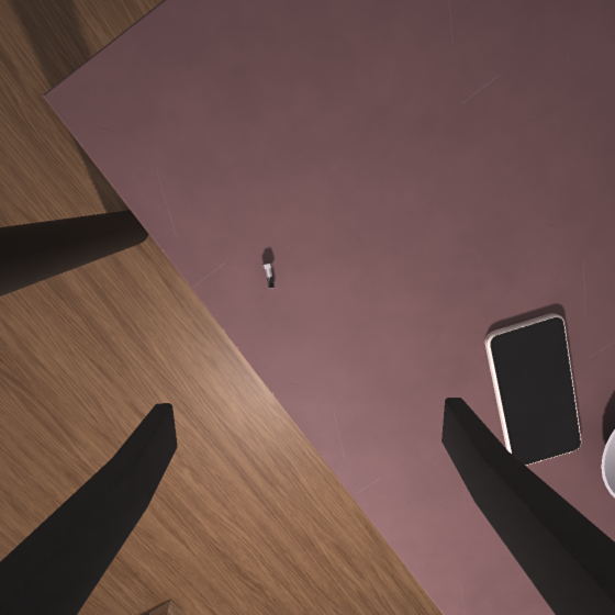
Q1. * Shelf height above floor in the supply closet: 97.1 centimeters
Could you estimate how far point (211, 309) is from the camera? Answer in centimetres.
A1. 38.4 centimeters.

